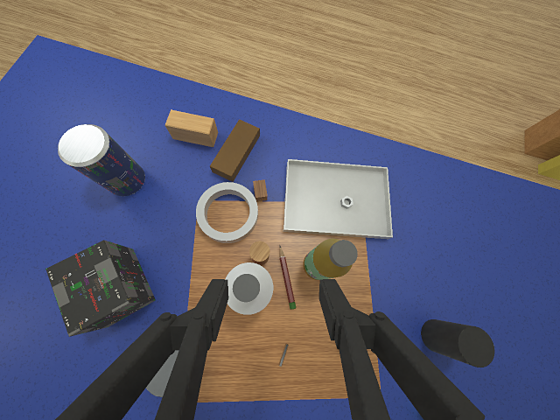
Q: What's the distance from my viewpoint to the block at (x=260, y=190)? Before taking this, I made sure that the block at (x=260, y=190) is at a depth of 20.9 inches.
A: 20.9 inches
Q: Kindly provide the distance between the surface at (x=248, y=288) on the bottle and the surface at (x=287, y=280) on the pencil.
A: 6.8 inches
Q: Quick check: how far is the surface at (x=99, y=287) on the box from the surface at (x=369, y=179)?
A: 21.4 inches
